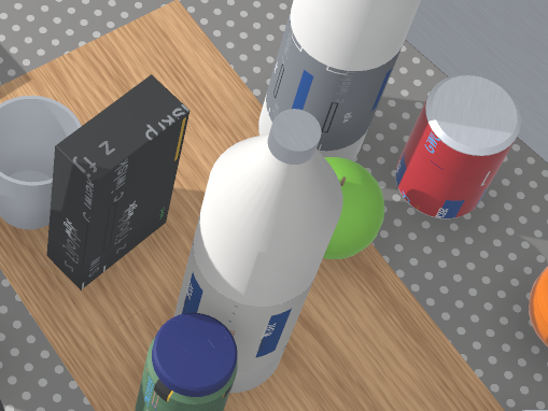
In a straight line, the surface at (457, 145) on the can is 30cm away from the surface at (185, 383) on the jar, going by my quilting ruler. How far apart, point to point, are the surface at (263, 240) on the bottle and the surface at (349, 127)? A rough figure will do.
approximately 28cm
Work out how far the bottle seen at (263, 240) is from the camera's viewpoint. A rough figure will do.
approximately 98cm
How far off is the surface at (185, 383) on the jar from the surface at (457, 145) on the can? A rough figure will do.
30cm
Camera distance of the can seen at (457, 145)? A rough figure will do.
approximately 120cm
